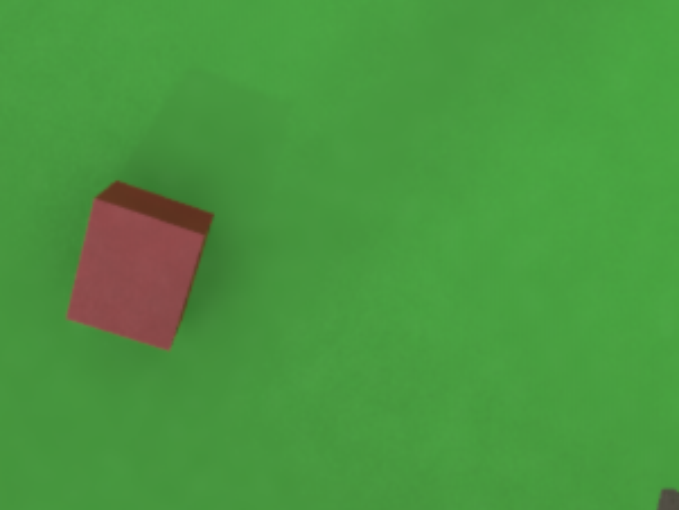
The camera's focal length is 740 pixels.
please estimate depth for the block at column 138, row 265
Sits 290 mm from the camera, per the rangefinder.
290 mm, as you mentioned.
